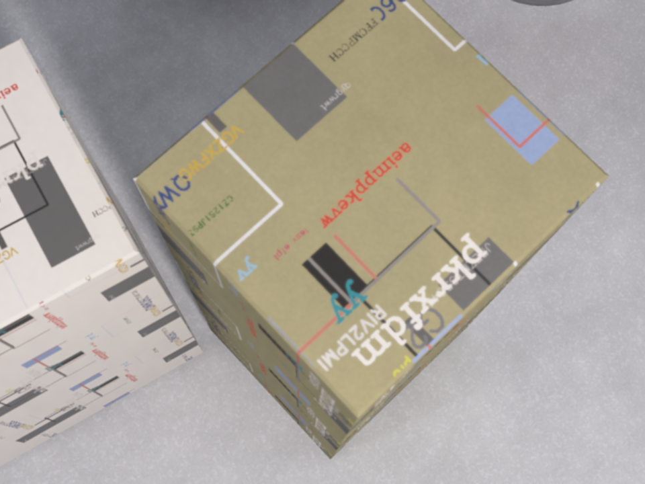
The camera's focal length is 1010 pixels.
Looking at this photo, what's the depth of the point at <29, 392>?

0.306 metres

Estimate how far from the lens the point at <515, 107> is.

0.22 metres

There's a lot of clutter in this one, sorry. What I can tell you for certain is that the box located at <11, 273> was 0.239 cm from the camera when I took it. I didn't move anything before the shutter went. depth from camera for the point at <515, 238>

0.213 metres

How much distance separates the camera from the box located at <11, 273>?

It looks closer to 0.239 metres, so I'd double-check that 0.239 cm.

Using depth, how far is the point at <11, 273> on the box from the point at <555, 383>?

0.236 metres

